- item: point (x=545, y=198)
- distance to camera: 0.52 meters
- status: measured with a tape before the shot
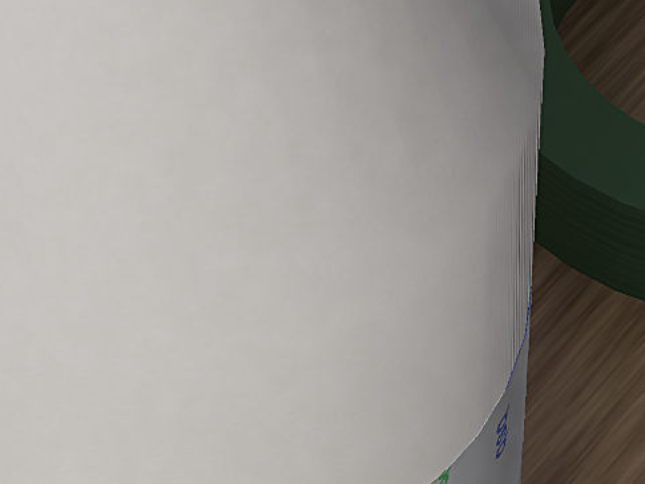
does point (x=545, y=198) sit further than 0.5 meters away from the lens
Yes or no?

yes

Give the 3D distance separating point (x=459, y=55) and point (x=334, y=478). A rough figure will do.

Straight line: 0.05 meters.

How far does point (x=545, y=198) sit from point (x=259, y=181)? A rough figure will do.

0.27 meters

